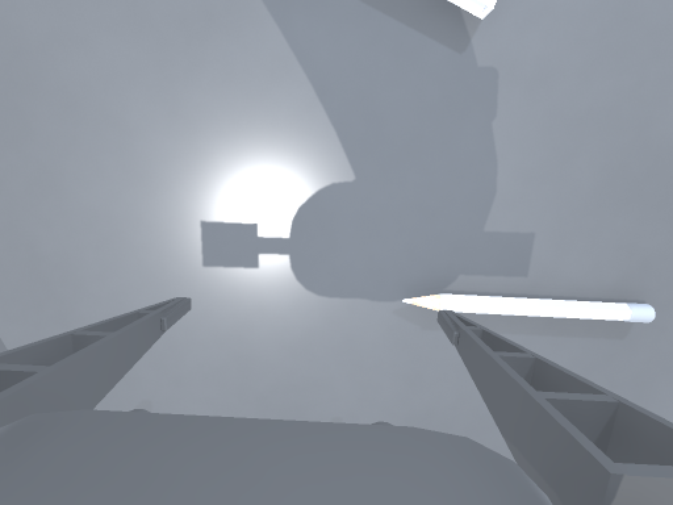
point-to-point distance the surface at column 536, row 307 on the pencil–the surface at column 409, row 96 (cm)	13.5
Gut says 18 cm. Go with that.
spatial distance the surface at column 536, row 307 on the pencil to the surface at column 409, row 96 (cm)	13.5
